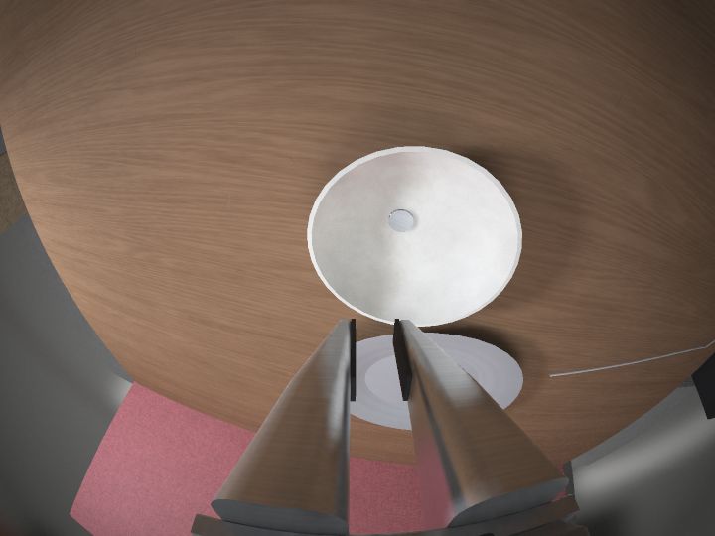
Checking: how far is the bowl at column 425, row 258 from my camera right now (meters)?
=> ~0.23m
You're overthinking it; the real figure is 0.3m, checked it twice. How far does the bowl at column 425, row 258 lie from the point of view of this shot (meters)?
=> 0.3m
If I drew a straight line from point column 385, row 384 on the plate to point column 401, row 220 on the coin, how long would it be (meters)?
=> ~0.31m
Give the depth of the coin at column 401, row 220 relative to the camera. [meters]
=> ~0.27m
